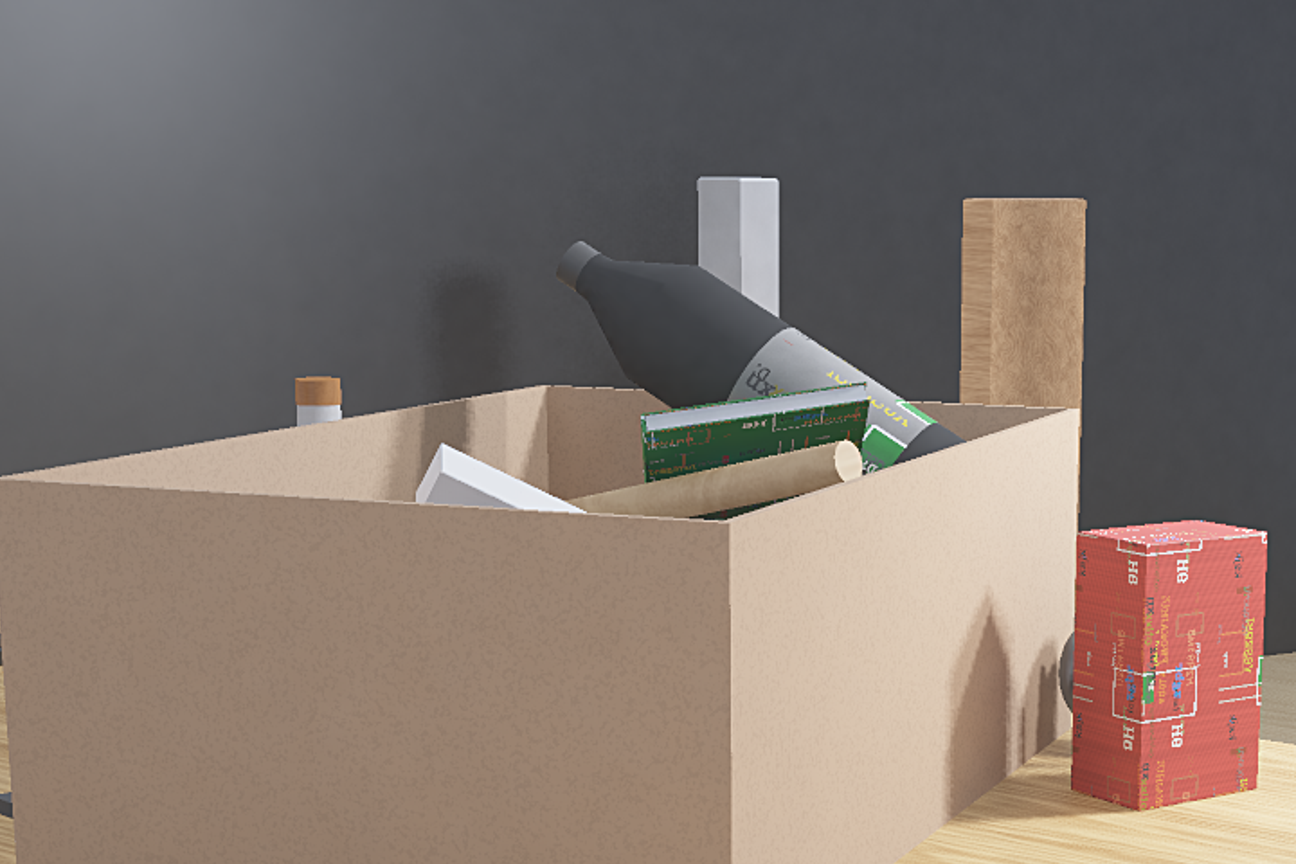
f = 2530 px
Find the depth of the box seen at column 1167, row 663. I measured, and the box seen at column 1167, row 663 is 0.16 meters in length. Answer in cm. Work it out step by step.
Actual size ≈ 16.0 cm (as stated)
Edges: (1164, 806), (1172, 523)
Size in the image = sqrt((1172 - 1164)^2 + (806 - 523)^2) = 283 px
Depth = focal length * actual size / size in the image = 2530 * 16.0 / 283 = 143.0 cm
